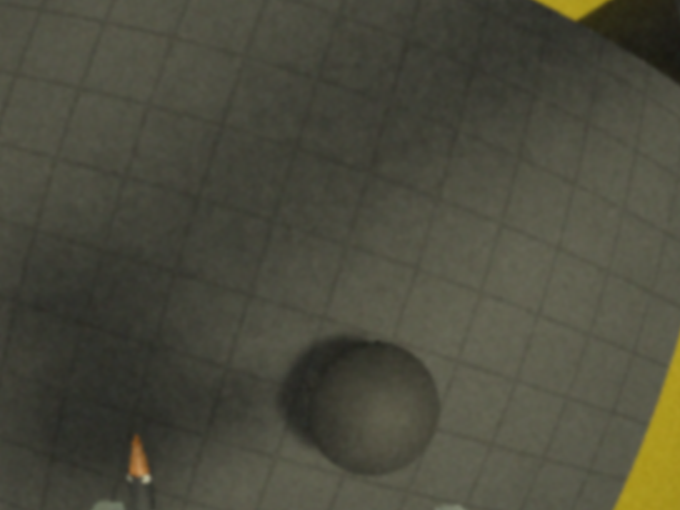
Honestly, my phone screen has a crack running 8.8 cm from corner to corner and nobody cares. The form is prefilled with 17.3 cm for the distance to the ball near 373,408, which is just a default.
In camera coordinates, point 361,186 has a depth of 25.5 cm.
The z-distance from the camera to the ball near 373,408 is 20.1 cm.
